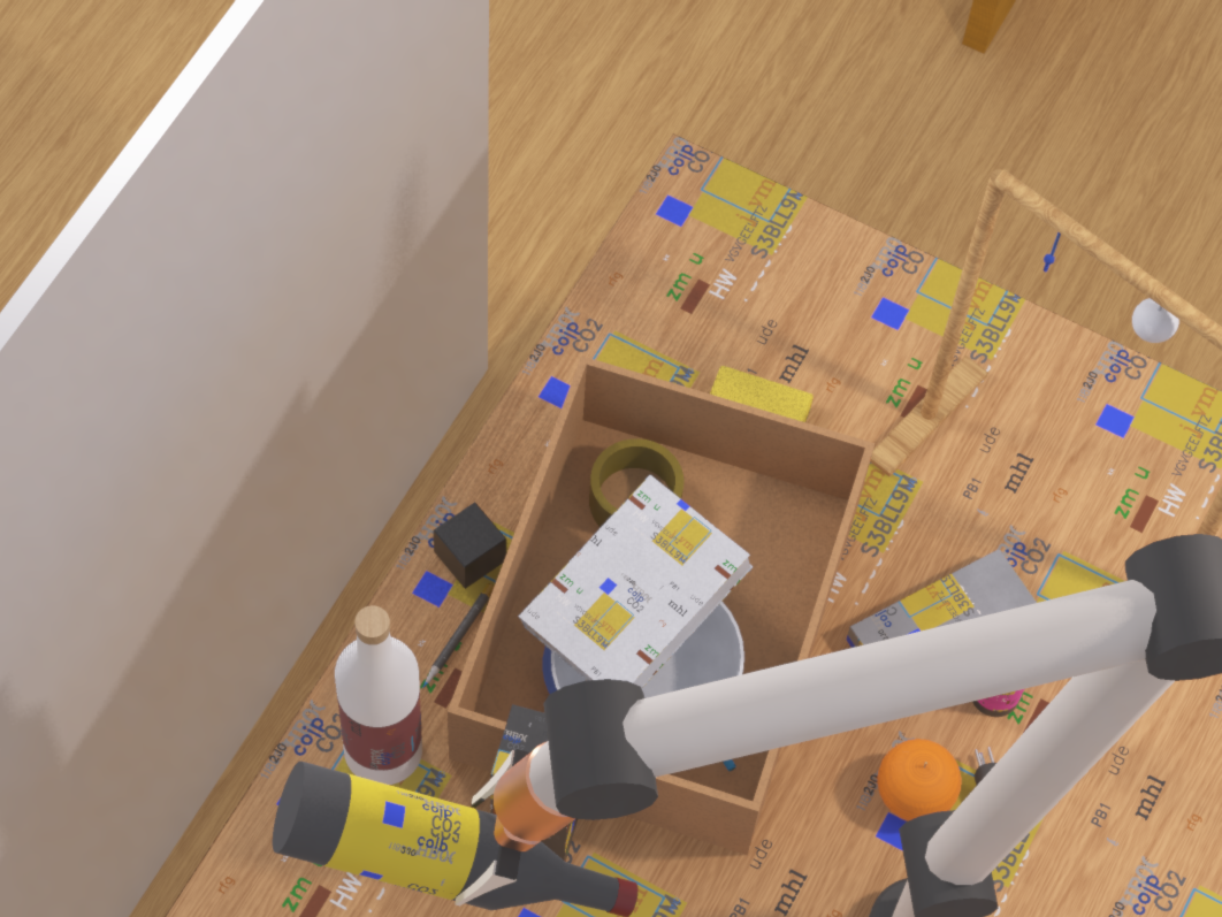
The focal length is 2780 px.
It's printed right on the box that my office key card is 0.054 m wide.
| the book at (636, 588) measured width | 0.13 m |
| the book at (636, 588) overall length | 0.19 m |
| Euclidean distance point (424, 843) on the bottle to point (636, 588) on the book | 0.49 m |
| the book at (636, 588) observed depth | 2.62 m |
